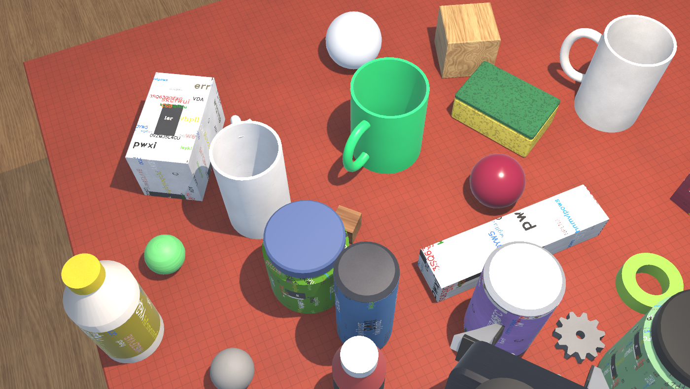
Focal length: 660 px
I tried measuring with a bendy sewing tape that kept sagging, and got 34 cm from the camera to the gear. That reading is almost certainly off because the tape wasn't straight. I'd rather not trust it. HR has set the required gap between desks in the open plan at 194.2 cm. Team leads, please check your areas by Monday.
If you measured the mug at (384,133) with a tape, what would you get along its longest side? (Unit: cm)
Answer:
Approximately 12.4 cm
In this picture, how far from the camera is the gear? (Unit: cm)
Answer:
Approximately 61.8 cm
